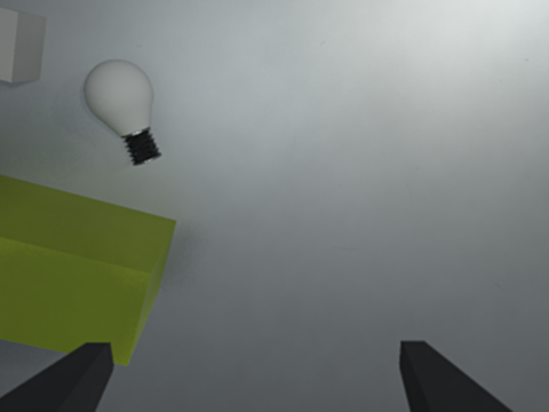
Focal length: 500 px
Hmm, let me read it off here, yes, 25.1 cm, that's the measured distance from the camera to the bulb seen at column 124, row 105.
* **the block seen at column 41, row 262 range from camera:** 22.6 cm
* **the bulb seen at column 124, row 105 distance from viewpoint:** 25.1 cm
